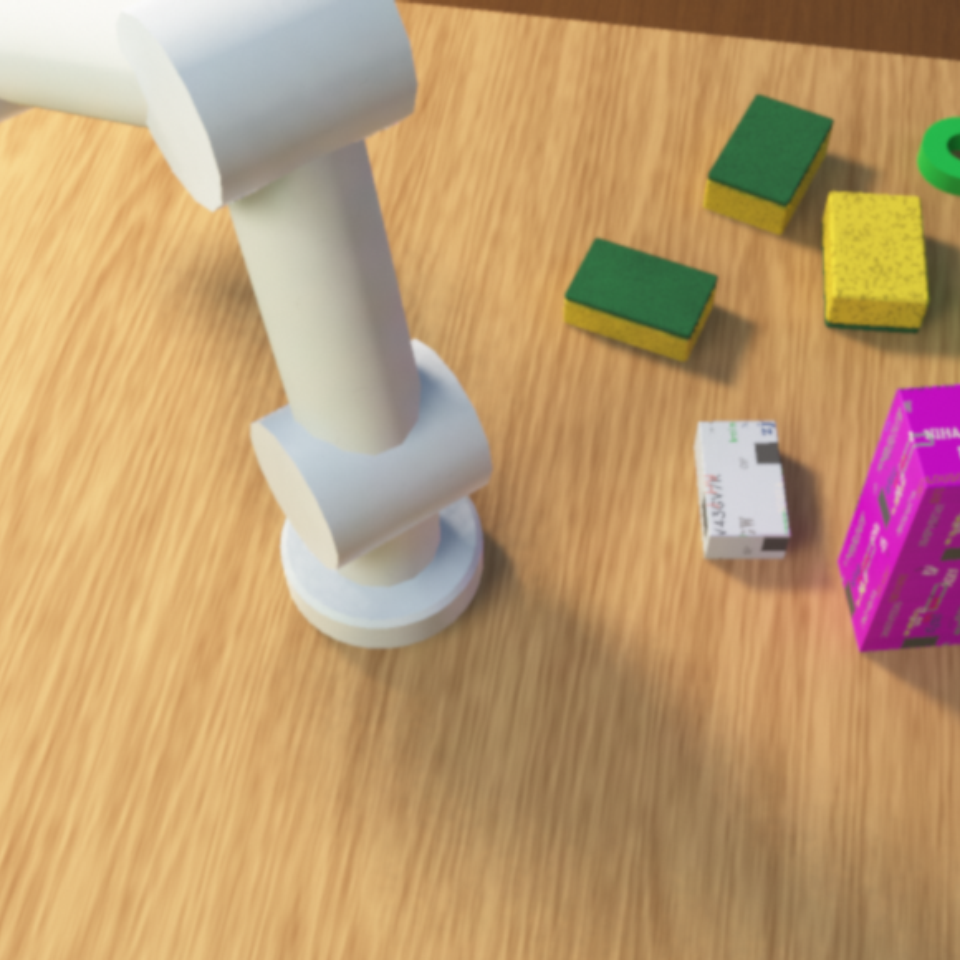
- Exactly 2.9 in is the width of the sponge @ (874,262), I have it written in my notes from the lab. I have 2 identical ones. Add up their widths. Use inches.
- 5.8 in
